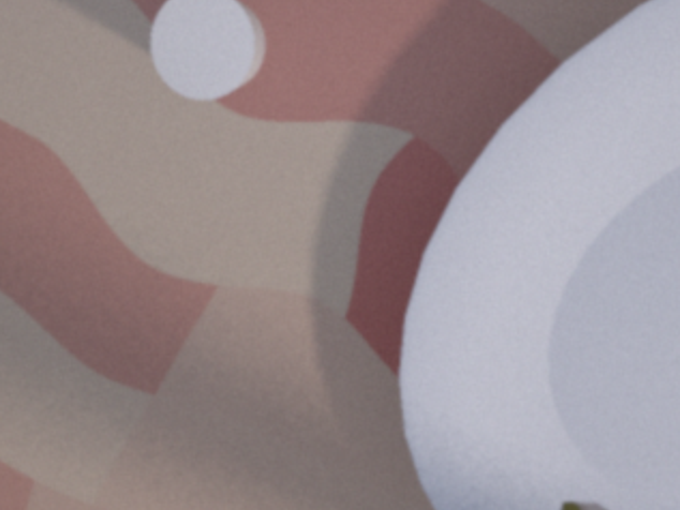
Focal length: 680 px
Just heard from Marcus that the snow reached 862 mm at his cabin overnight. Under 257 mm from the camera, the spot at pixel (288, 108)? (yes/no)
yes
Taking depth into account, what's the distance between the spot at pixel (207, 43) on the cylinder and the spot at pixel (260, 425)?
135 mm
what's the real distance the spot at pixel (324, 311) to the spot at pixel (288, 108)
67 mm
